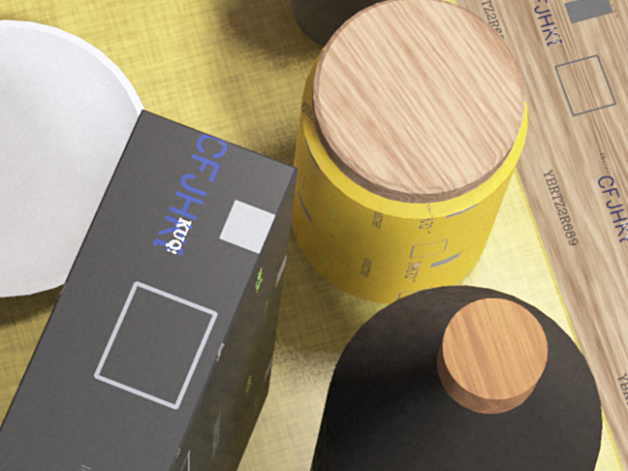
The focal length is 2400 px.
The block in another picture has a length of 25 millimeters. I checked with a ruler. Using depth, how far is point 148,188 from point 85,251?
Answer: 28 millimeters.
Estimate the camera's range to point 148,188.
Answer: 737 millimeters.
